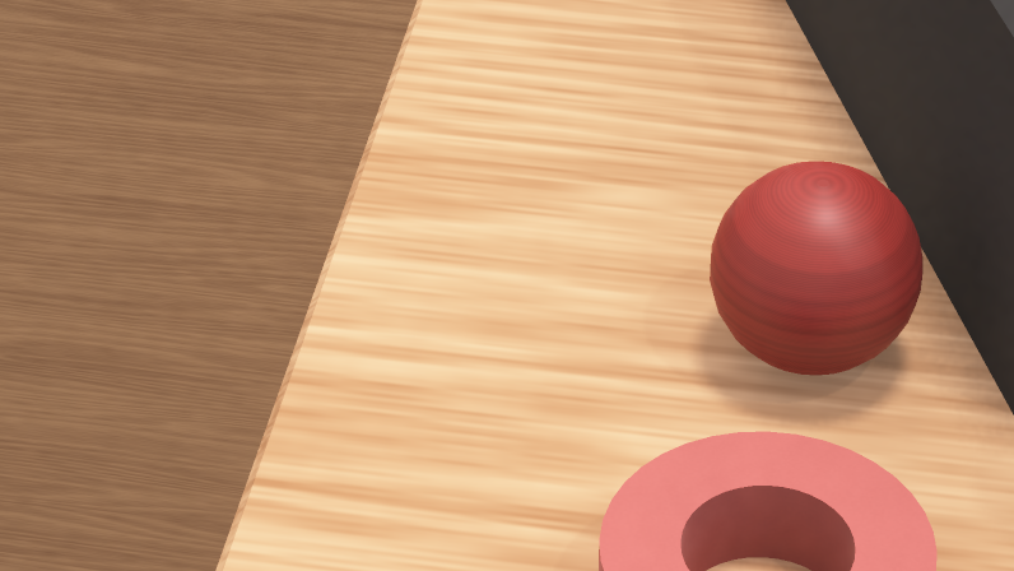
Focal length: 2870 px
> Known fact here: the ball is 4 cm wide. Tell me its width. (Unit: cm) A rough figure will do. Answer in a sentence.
The width of the ball is 4 cm.
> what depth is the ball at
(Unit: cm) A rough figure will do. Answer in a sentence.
The ball sits 53 cm from the camera.
